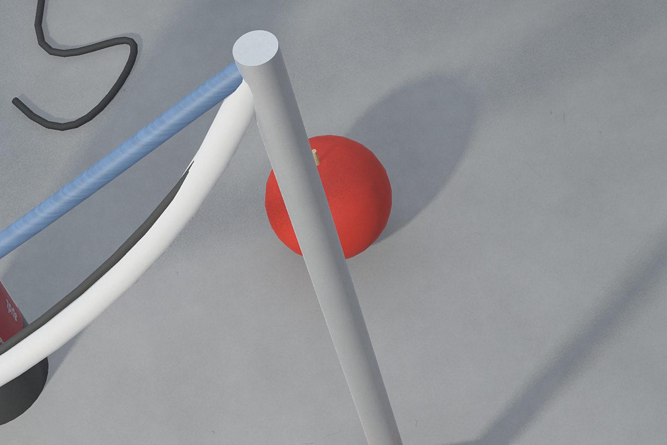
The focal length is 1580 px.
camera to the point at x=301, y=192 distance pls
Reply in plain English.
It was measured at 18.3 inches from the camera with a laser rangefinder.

The distance from the camera to the point at x=301, y=192 is 18.3 inches.

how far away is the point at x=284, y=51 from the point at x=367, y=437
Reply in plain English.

Taking depth into account, the point at x=367, y=437 and the point at x=284, y=51 are 11.9 inches apart.

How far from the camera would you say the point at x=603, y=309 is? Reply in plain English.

Measured from the camera, the point at x=603, y=309 is 28.3 inches away.

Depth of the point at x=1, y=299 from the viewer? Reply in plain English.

The distance from the camera to the point at x=1, y=299 is 27.6 inches.

